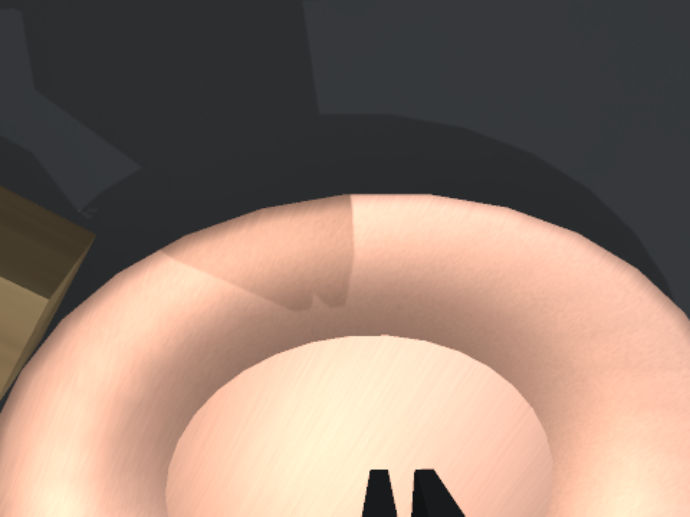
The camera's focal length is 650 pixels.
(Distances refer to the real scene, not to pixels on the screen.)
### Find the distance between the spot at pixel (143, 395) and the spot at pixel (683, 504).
Approximately 5 inches

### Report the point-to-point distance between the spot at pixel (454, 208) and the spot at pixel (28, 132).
Approximately 3.2 inches

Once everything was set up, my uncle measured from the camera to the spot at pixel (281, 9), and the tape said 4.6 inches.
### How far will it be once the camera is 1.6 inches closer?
3 inches

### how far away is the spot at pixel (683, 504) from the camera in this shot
Approximately 6 inches

